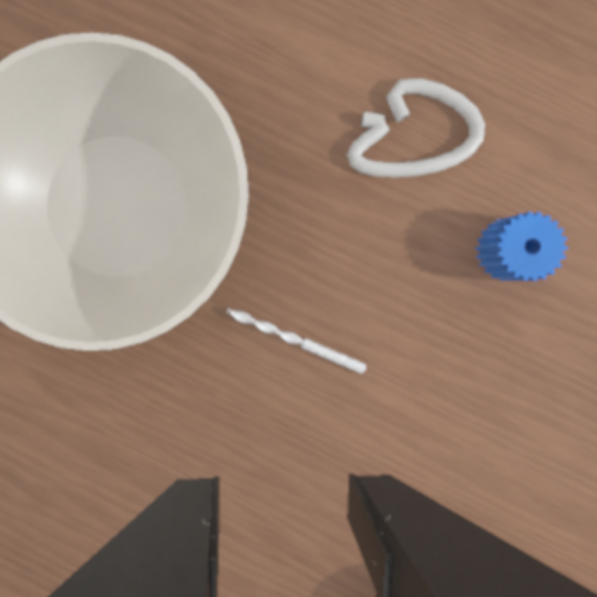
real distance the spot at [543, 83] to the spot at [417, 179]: 0.068 m
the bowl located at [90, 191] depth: 0.211 m
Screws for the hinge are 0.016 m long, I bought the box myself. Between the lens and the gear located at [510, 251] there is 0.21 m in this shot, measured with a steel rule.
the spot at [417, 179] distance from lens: 0.227 m
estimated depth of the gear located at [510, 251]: 0.21 m
